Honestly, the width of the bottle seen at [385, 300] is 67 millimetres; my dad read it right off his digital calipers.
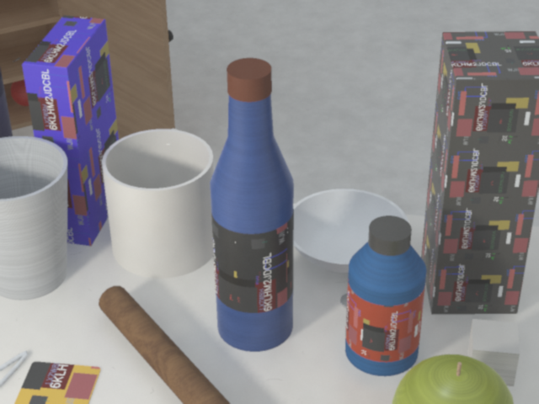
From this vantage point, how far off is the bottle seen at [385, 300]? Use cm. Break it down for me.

Actual size: about 6.7 cm (from the question)
Endpoints: (347, 293), (423, 297)
Apparent size = sqrt((423 - 347)^2 + (297 - 293)^2) = 76 px
Focal length: about 1070 px
Depth = focal length * actual size / apparent size = 1070 * 6.7 / 76 = 94.3 cm
